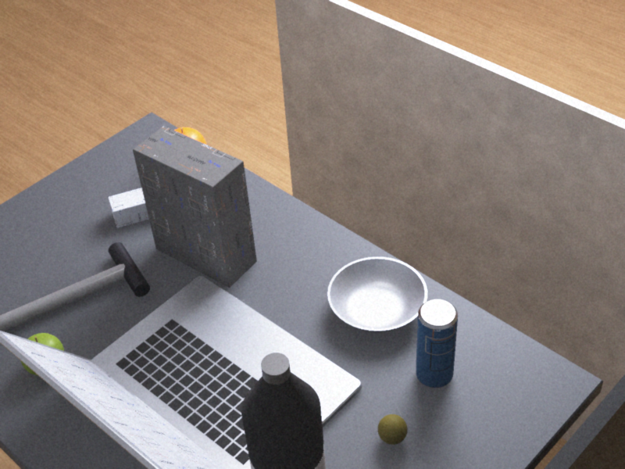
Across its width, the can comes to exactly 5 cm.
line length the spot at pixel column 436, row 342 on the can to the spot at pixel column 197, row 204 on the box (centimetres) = 41
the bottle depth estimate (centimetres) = 101
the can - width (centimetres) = 5
